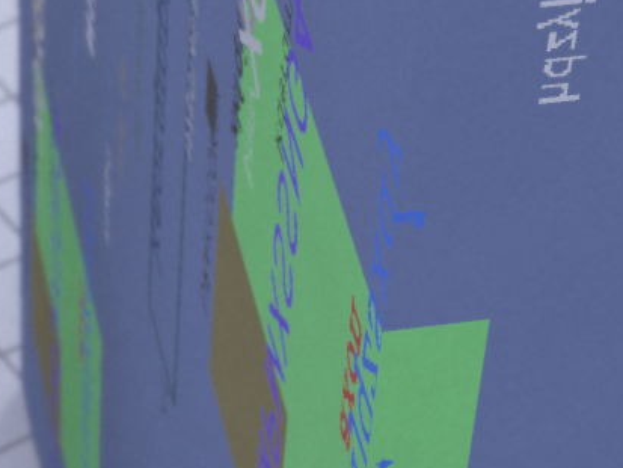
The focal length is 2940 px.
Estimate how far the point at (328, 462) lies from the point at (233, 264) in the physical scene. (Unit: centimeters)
4
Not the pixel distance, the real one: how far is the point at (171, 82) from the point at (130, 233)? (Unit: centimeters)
4.7
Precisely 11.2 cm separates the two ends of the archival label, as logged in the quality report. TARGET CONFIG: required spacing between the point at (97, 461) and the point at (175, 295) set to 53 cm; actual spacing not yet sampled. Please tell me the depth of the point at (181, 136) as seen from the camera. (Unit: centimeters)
30.6
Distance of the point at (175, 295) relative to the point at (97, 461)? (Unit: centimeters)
9.3
